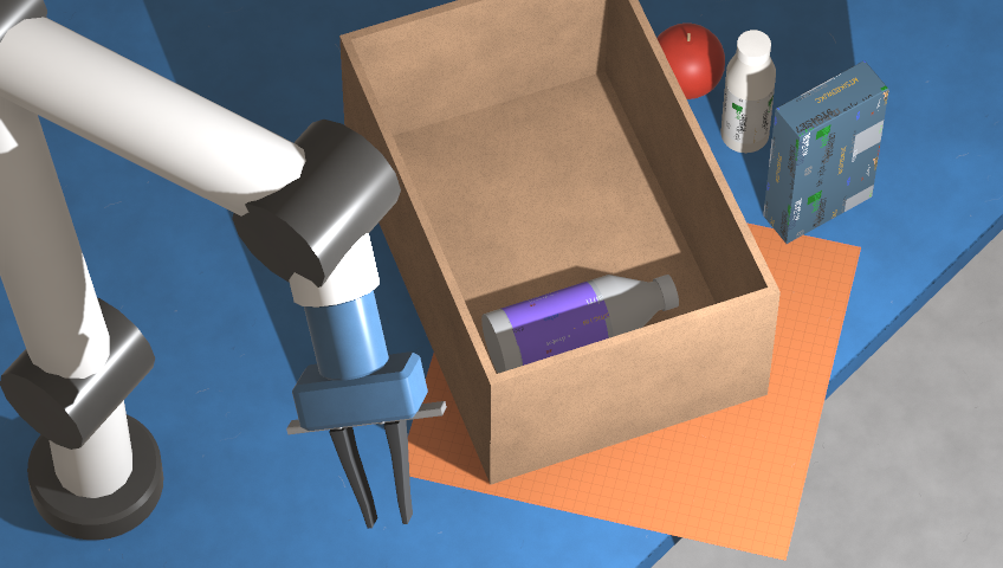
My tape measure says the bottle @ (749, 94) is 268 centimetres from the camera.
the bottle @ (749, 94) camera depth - 268 centimetres
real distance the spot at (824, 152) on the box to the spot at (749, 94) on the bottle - 9 centimetres
